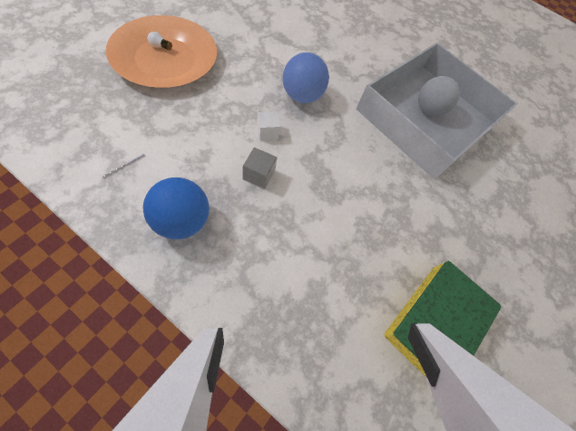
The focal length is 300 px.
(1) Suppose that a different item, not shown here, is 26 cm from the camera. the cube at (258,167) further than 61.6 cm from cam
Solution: No
